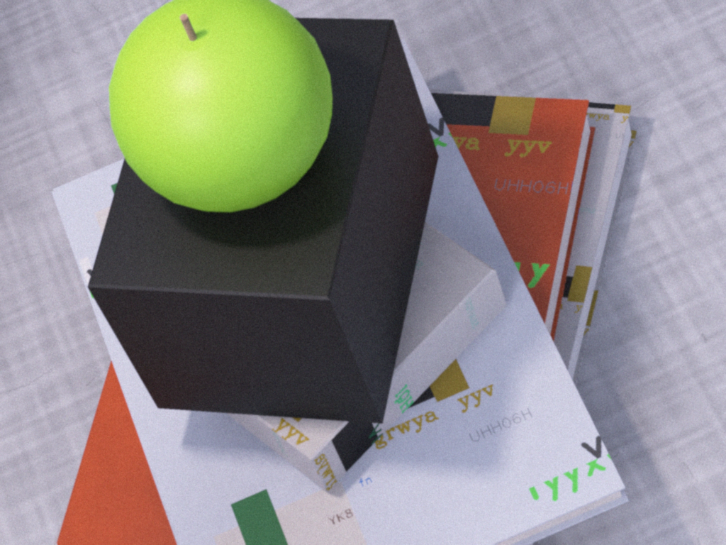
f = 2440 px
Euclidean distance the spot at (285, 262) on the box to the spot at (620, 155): 210 millimeters.
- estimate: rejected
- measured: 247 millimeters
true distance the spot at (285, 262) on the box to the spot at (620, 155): 247 millimeters.
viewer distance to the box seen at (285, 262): 884 millimeters.
